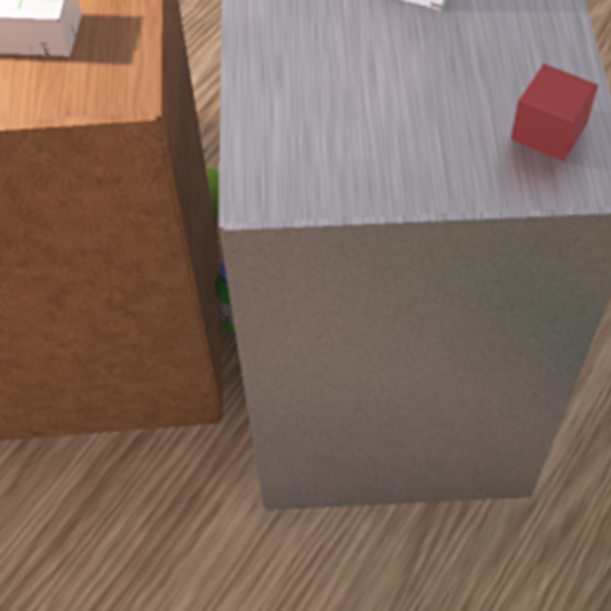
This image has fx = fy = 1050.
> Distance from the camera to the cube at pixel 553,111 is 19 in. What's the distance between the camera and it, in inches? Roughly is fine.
19 in
